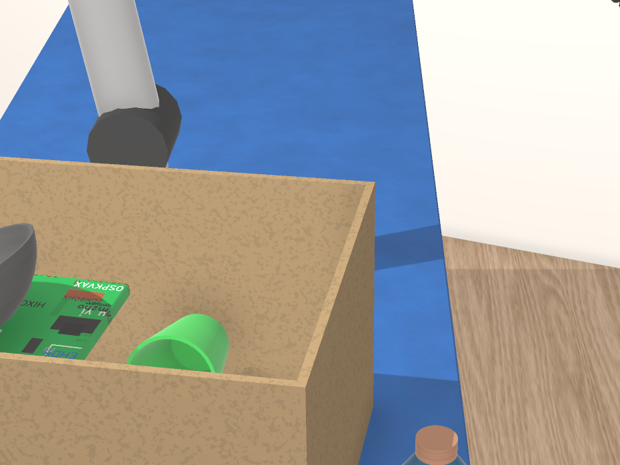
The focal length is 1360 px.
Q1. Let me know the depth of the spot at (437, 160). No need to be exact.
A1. approx. 3.42 m

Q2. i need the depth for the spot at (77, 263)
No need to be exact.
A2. approx. 1.19 m

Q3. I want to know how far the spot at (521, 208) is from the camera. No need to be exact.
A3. approx. 3.39 m

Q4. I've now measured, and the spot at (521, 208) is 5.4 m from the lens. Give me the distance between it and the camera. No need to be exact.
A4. 5.4 m

